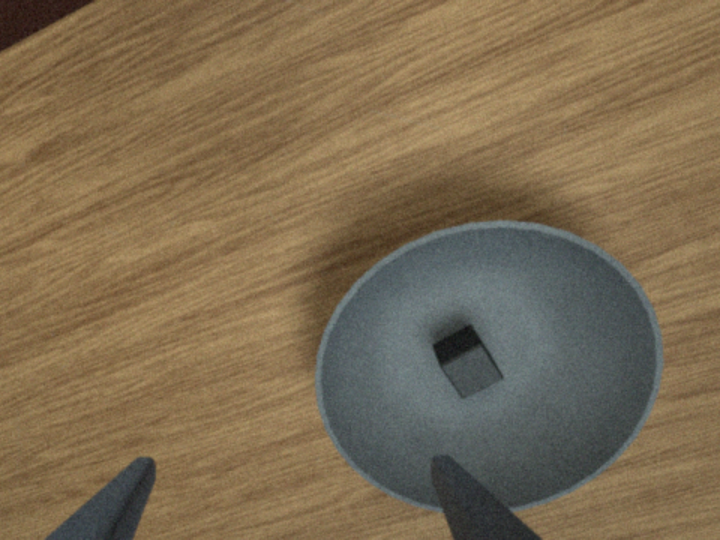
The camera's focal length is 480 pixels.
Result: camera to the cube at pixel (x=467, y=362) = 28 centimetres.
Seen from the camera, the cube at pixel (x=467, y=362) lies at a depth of 28 centimetres.
